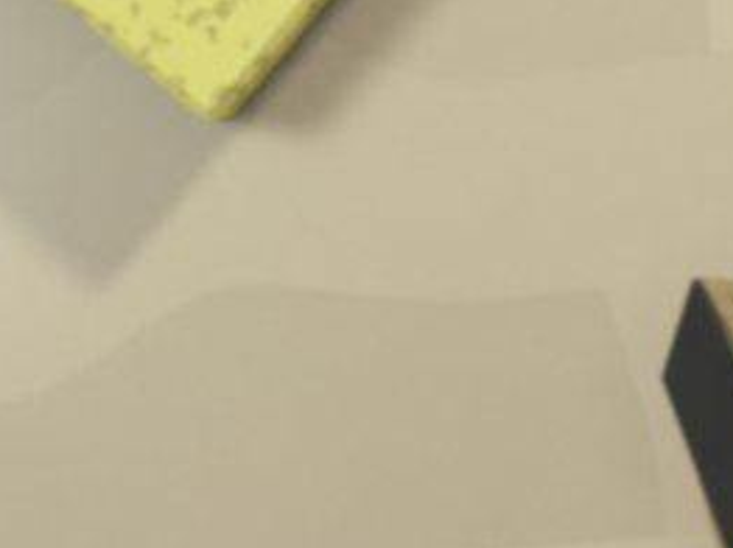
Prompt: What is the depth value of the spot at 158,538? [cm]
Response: About 27.8 centimeters

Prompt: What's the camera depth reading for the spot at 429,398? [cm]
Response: About 27.5 centimeters

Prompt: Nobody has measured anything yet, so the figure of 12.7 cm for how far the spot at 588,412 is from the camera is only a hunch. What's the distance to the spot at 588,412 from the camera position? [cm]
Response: About 27.5 centimeters

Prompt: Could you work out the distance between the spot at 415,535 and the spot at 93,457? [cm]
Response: About 6.8 centimeters

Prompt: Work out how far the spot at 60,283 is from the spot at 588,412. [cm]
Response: About 11 centimeters

